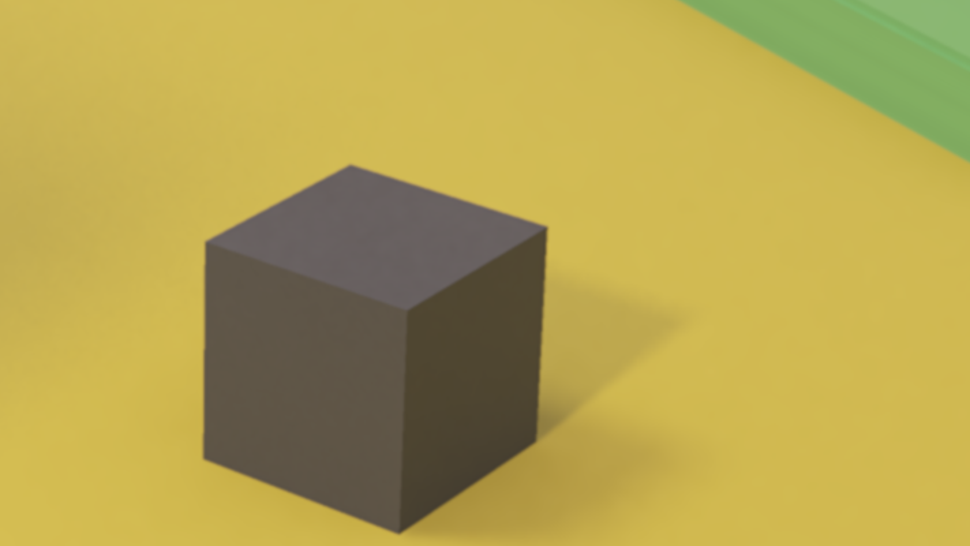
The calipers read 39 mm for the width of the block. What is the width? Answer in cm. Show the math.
Physical span ≈ 3.9 cm, as given
Answer: 3.9 cm
